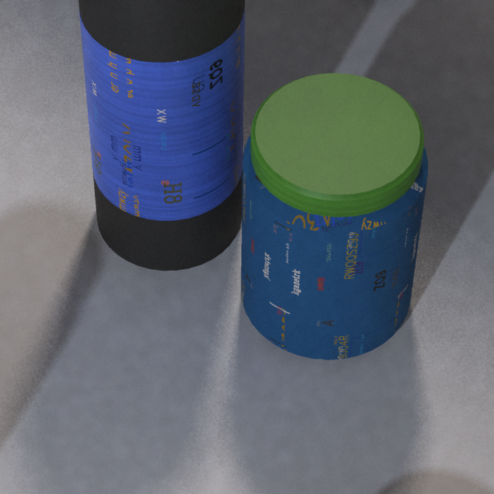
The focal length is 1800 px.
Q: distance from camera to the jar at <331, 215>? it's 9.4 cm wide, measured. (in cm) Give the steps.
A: True size = 9.4 cm (your figure)
Edges: (242, 214), (421, 218)
Apparent size = √((421 − 242)² + (218 − 214)²) = 179 px
Distance from the camera = focal length × true size / apparent size = 1800 × 9.4 / 179 = 94.5 cm
